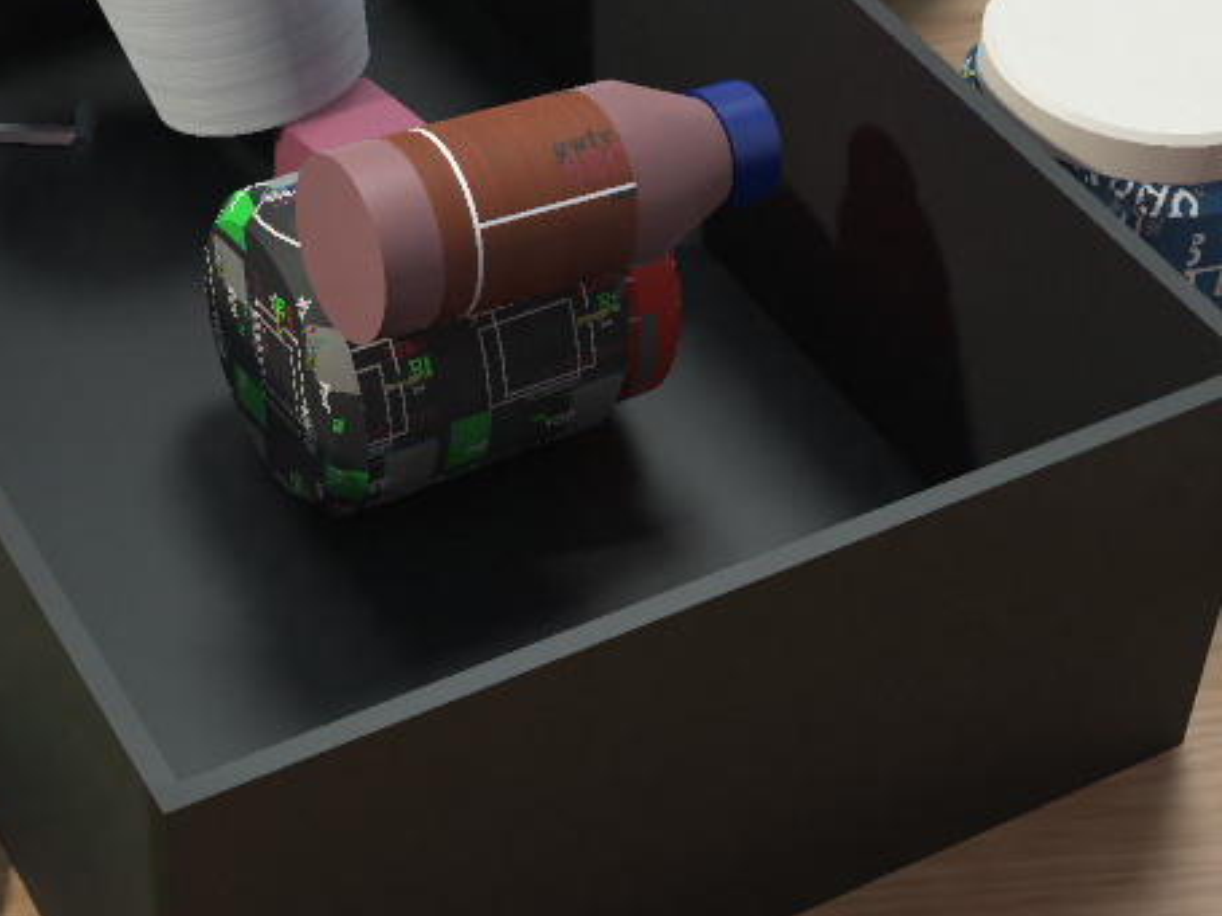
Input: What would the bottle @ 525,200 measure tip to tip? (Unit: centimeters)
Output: 11.6 centimeters
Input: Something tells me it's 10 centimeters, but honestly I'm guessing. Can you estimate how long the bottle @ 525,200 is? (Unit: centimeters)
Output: 11.6 centimeters
